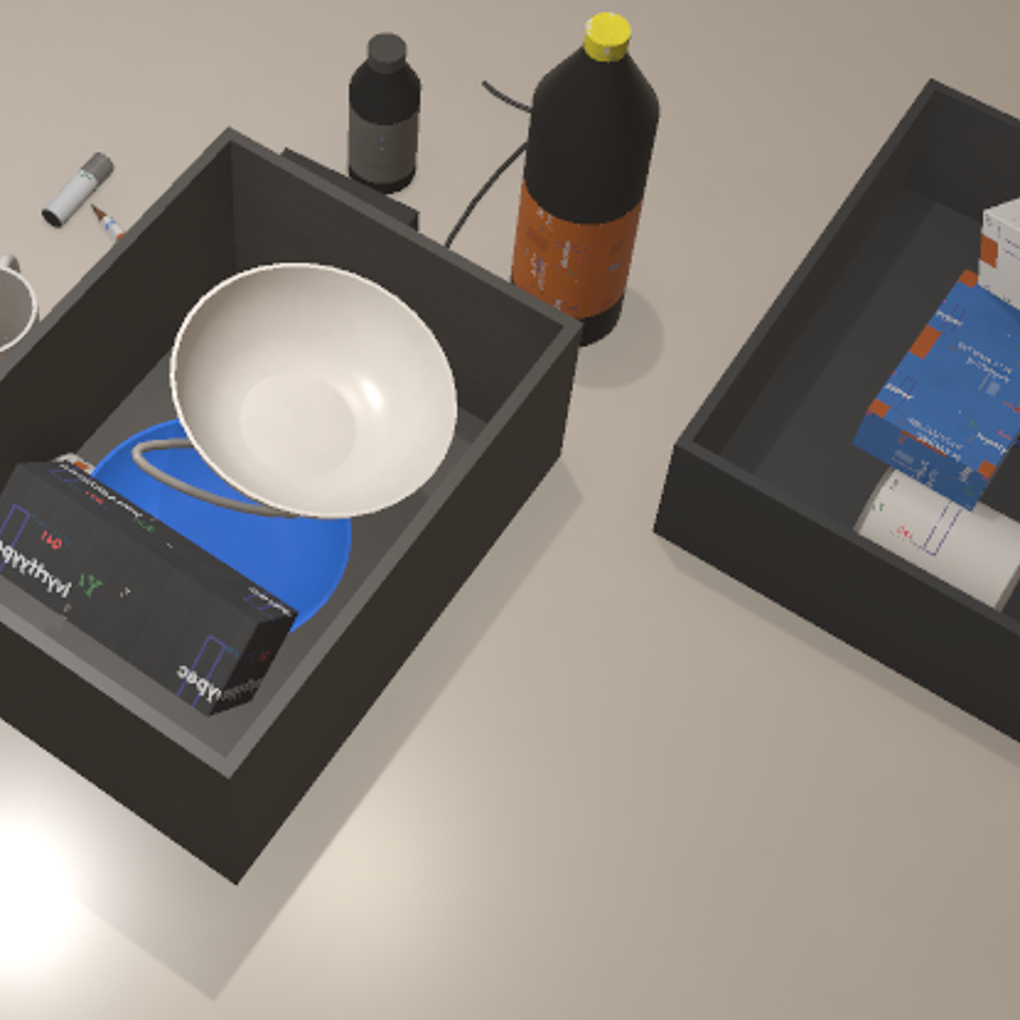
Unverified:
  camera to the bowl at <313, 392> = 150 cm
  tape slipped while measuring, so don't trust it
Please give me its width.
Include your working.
Depth ≈ 146.6 cm
Edges: (173, 390), (453, 390)
Size in pixels = 453 - 173 = 280 px
Focal length ≈ 2200 px
True size = depth · size in pixels / focal length = 146.6 · 280 / 2200 = 18.7 cm
